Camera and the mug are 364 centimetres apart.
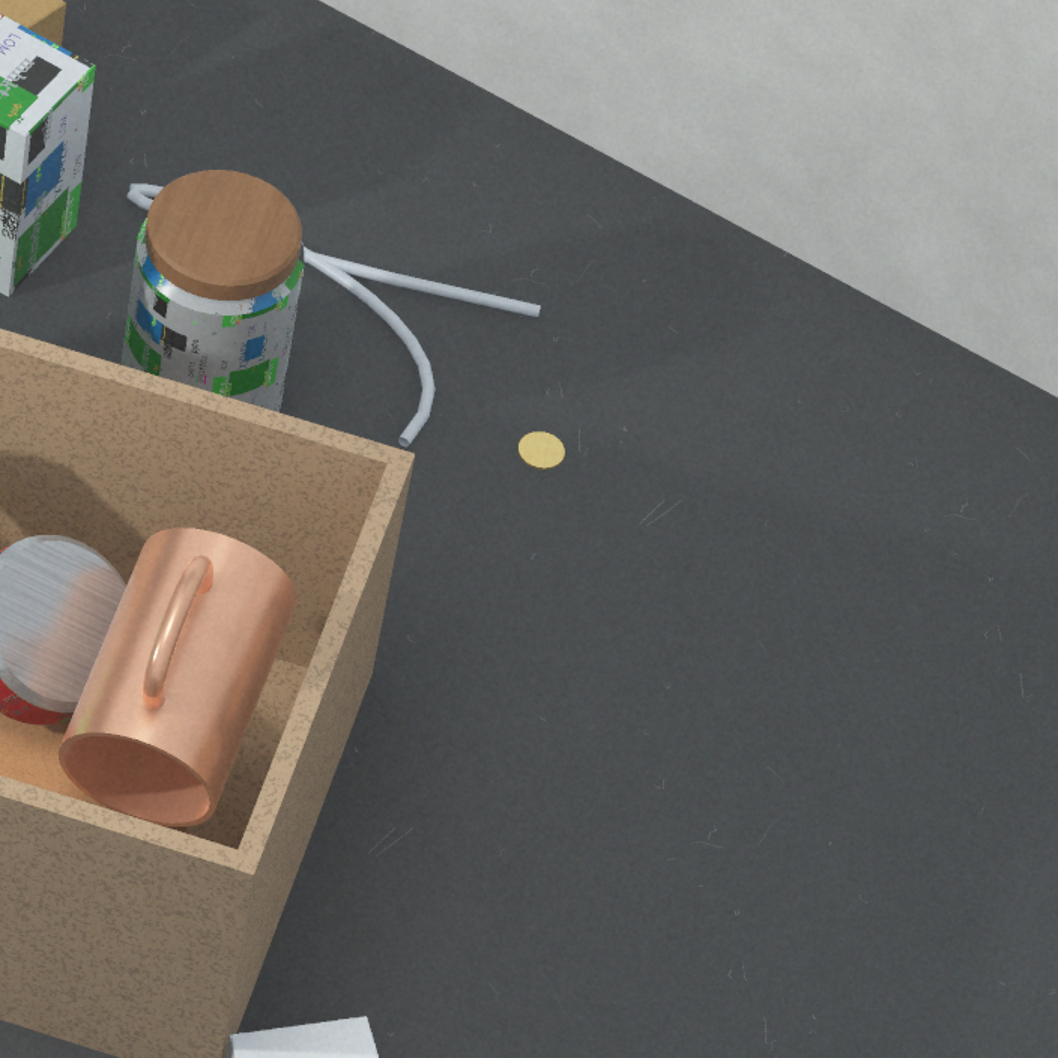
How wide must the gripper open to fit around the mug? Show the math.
Depth ≈ 364.0 cm (from the question)
Opposite edges: (103, 646), (254, 706)
Size in the image = √((254 − 103)² + (706 − 646)²) = 162 px
Focal length ≈ 5800 px
Actual size = depth × size in the image / focal length = 364.0 × 162 / 5800 = 10.2 cm
